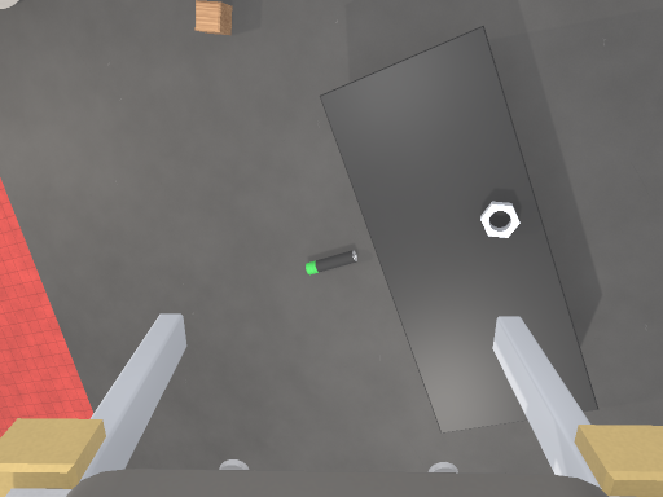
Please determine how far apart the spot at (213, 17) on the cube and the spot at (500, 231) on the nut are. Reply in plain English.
The vector from the spot at (213, 17) on the cube to the spot at (500, 231) on the nut has a length of 0.265 m.

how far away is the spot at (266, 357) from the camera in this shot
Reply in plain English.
In camera coordinates, the spot at (266, 357) has a depth of 0.478 m.

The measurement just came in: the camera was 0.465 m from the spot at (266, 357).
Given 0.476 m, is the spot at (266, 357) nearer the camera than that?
yes

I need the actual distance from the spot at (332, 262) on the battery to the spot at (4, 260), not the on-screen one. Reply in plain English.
A string stretched from the spot at (332, 262) on the battery to the spot at (4, 260) would measure 1.489 m.

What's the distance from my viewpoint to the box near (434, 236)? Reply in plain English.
The camera sees the box near (434, 236) at a depth of 0.312 m.

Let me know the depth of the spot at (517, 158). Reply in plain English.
The spot at (517, 158) sits 0.287 m from the camera.

